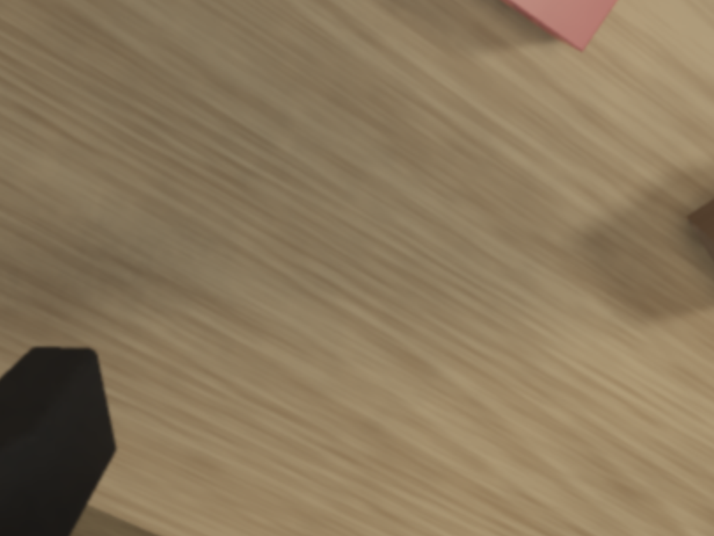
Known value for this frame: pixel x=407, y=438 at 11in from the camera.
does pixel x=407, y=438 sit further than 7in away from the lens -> Yes
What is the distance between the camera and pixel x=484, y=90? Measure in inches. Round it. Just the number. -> 9
